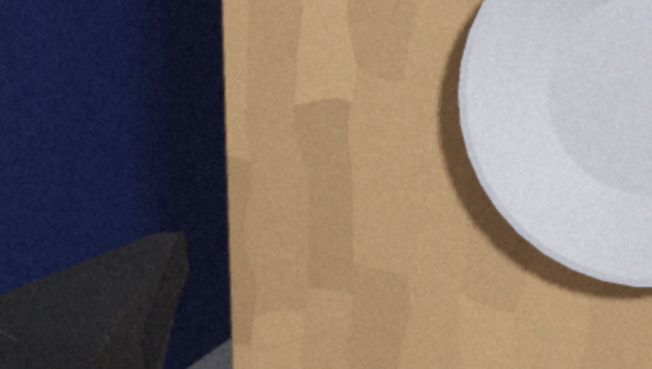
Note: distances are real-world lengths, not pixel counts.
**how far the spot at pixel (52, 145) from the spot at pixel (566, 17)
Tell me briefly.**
roughly 0.57 meters

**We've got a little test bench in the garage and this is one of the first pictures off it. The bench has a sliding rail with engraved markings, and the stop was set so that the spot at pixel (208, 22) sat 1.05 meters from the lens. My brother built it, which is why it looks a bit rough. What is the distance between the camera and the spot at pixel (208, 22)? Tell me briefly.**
1.05 meters, as you mentioned.

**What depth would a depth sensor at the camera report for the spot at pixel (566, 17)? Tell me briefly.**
Depth: 0.38 meters.

